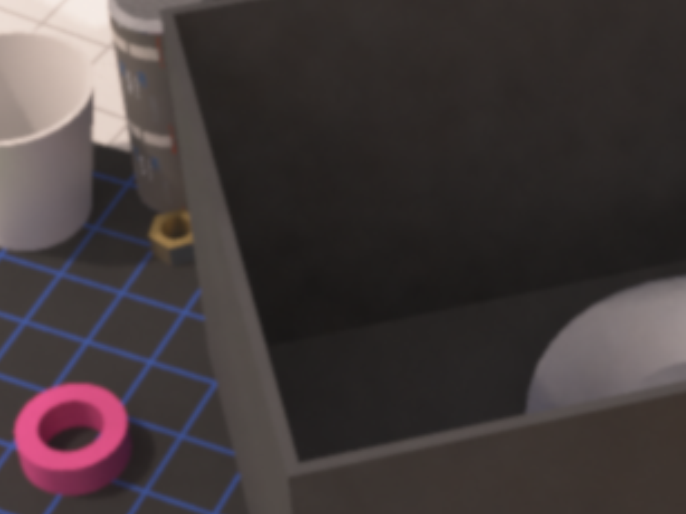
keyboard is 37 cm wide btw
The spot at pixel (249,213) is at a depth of 96.2 cm.
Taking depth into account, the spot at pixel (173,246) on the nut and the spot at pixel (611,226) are 22.5 cm apart.
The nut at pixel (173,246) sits 106.6 cm from the camera.
